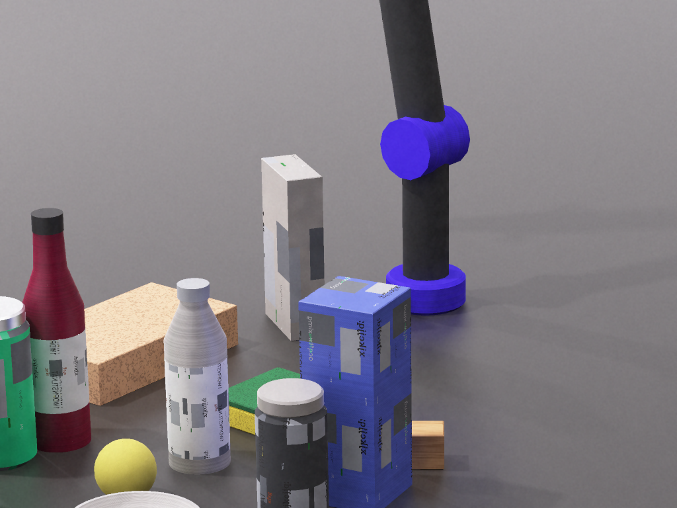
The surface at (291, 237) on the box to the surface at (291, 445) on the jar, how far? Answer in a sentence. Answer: The straight-line distance between the surface at (291, 237) on the box and the surface at (291, 445) on the jar is 0.49 m.
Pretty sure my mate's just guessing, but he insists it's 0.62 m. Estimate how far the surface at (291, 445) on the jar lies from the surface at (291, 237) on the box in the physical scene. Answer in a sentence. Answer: Between the surface at (291, 237) on the box and the surface at (291, 445) on the jar, the distance is 0.49 m.
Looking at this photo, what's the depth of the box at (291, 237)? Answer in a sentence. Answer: The box at (291, 237) has a depth from the camera of 2.5 m.
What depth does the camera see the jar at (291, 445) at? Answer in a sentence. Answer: The z-distance from the camera to the jar at (291, 445) is 2.04 m.
